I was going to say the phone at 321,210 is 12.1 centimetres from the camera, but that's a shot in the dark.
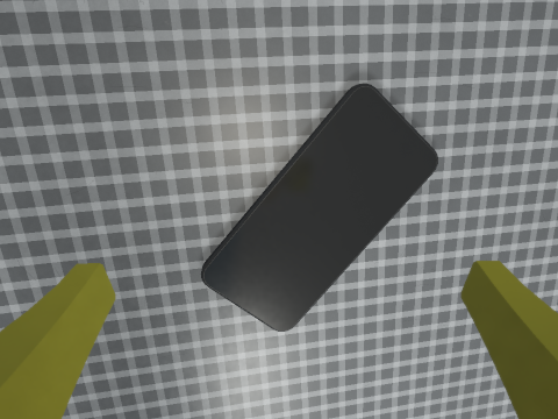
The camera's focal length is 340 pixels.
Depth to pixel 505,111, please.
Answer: 21.1 centimetres
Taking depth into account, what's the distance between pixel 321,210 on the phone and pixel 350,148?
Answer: 4 centimetres
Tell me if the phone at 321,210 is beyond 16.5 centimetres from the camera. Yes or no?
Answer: yes
